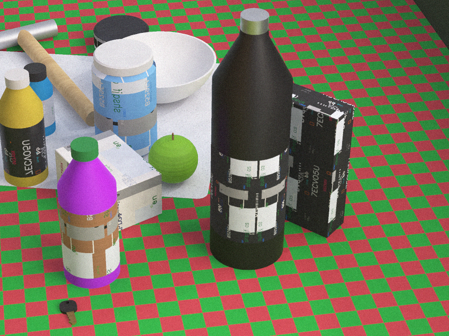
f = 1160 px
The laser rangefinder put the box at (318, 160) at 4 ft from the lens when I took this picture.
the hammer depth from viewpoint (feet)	5
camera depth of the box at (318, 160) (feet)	4
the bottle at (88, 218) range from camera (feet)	4
